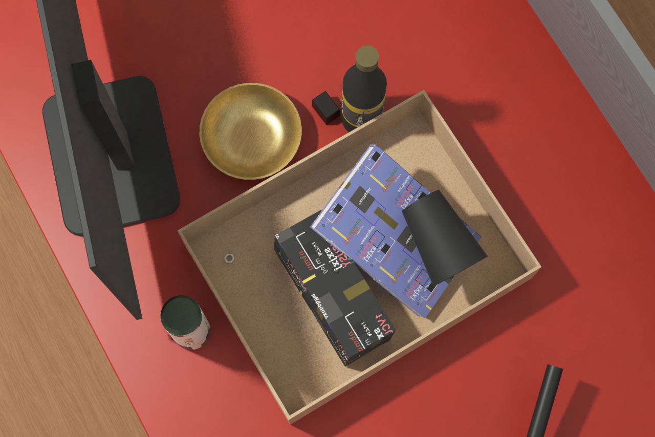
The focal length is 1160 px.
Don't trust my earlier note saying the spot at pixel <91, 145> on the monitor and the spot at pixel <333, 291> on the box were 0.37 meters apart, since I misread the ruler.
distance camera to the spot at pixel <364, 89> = 1.55 meters
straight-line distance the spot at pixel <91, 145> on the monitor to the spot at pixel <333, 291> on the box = 0.38 meters
